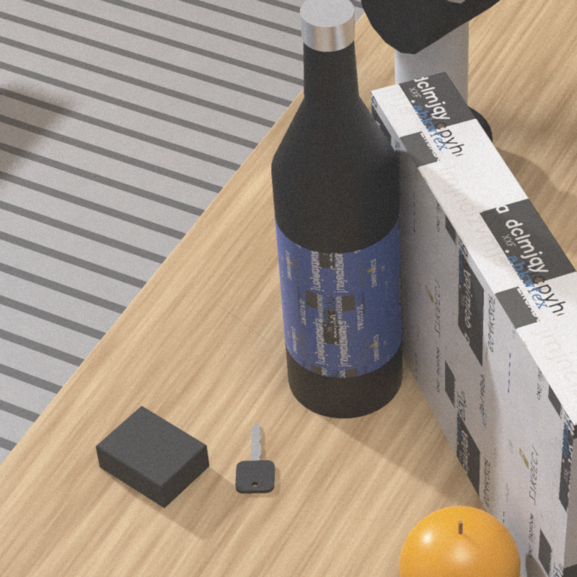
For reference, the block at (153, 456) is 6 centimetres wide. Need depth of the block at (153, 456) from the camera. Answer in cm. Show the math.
Real size = 6.0 cm (given)
Edges: (113, 431), (193, 481)
Apparent size = √((193 - 113)² + (481 - 431)²) = 94 px
Focal length ≈ 1940 px
Depth = focal length × real size / apparent size = 1940 × 6.0 / 94 = 123.8 cm
